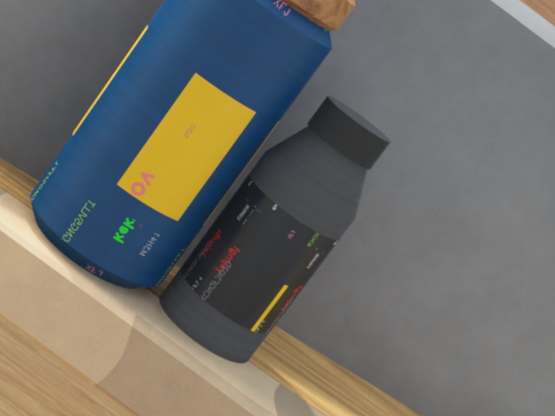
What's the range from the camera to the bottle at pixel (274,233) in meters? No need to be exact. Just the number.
0.5

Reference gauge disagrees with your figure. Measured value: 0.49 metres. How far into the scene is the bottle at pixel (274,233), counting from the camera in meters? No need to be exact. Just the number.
0.49

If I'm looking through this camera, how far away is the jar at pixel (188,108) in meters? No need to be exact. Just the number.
0.47

